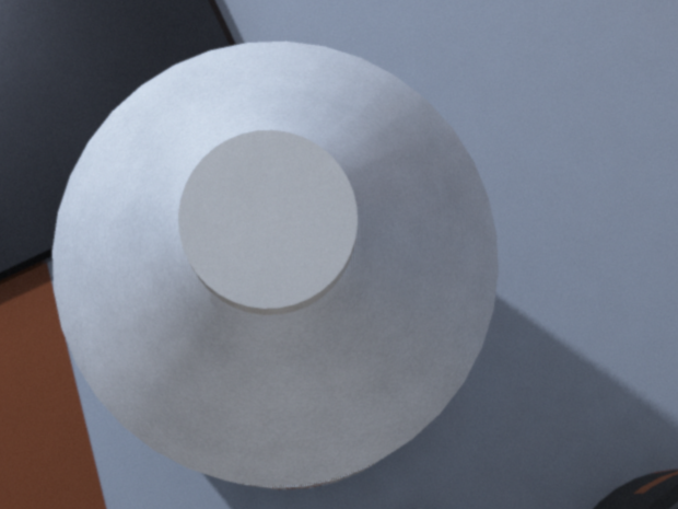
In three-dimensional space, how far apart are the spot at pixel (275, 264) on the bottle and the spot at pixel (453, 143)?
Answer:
87 mm
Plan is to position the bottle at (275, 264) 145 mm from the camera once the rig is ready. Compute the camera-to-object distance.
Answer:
431 mm
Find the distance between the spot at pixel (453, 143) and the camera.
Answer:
509 mm
